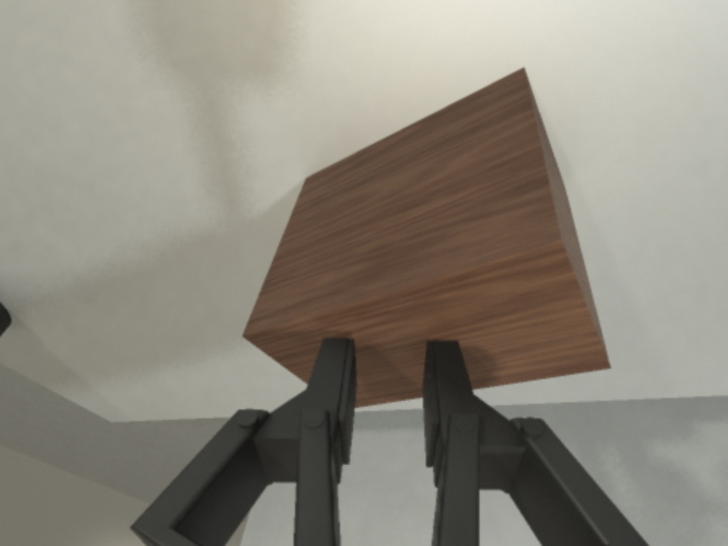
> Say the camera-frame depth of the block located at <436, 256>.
0.104 meters.
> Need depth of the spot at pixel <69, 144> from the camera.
0.195 meters.
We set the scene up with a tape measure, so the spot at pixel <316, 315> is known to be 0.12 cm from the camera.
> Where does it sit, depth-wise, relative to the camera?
I think there's been a mix-up: it looks like 0.117 meters, not 0.12 cm.
